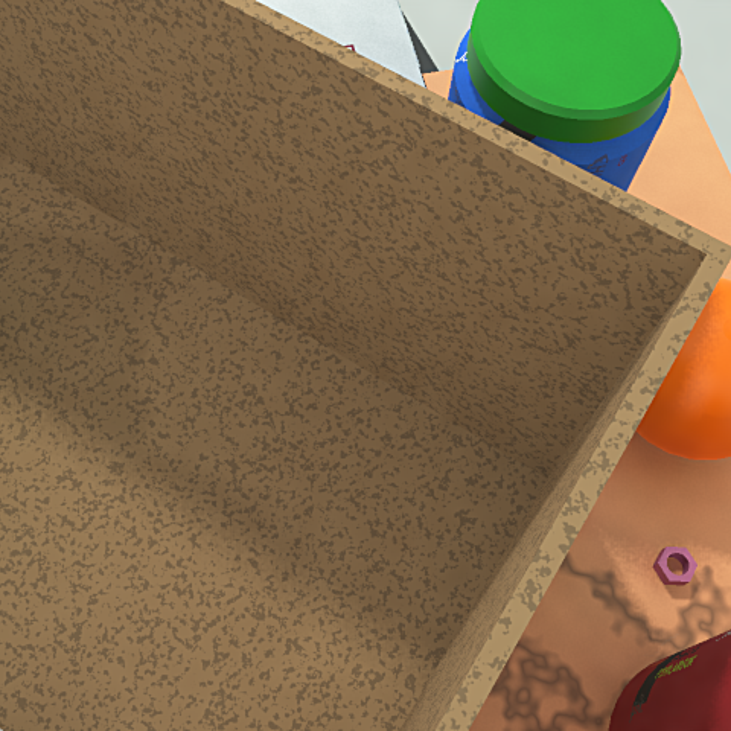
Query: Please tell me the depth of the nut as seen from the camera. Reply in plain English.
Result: Measured from the camera, the nut is 36.2 cm away.
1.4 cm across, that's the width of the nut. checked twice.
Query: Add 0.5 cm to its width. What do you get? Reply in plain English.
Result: That comes to 1.9 cm.
